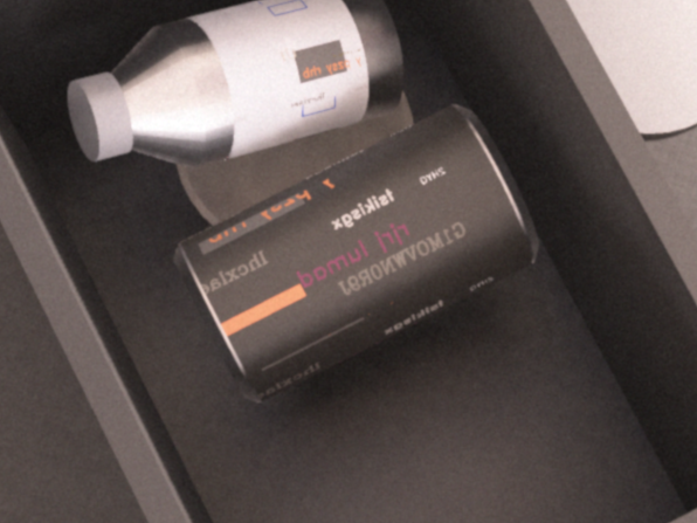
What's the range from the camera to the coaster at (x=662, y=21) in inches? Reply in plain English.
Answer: I'd estimate 37in.
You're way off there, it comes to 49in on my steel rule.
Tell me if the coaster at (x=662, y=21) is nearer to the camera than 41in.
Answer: no
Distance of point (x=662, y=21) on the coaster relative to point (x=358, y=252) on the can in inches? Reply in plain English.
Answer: I get 12in.
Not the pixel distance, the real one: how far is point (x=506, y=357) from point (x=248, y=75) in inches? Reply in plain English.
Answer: Straight line: 10in.
